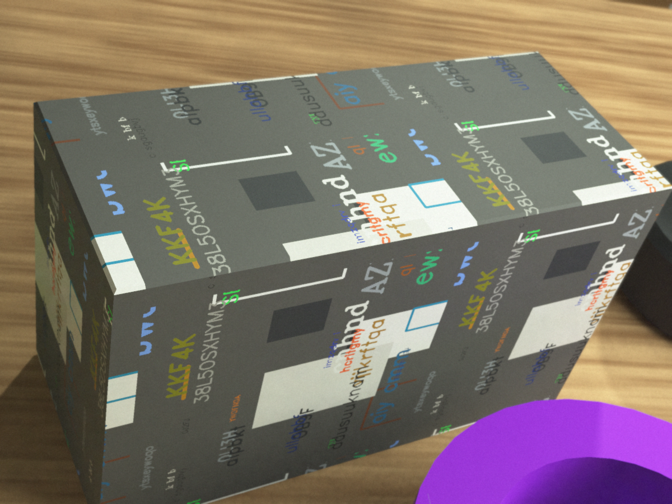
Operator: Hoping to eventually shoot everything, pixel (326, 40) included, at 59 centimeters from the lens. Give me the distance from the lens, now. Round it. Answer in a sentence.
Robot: The depth at pixel (326, 40) is 49 centimeters.
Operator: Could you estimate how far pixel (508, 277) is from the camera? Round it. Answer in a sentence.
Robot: The distance from the camera to pixel (508, 277) is 27 centimeters.
